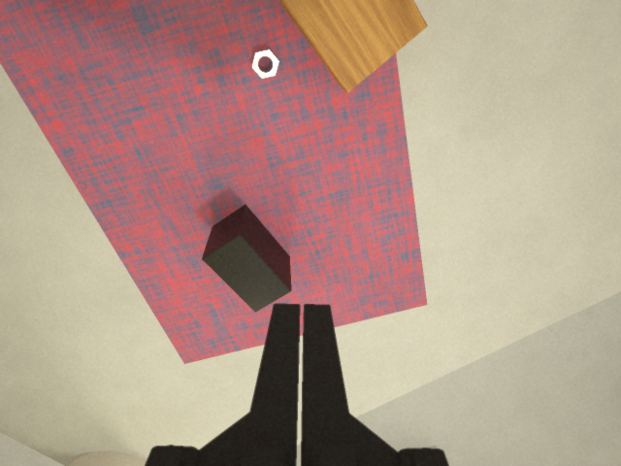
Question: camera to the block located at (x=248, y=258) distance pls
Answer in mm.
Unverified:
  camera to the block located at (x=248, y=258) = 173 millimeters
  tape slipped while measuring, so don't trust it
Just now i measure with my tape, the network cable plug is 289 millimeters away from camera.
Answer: 218

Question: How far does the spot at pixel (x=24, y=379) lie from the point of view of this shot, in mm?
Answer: 307

